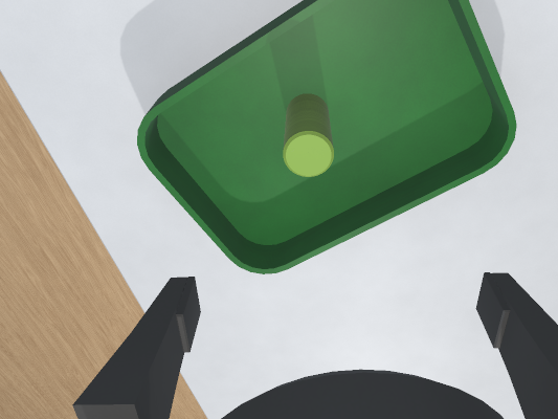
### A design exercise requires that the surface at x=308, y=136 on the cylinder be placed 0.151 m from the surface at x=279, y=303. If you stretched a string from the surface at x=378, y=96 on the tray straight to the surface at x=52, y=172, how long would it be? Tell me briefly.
Approximately 1.34 m.

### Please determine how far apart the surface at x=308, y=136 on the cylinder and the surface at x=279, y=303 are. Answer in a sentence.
My estimate is 0.177 m.

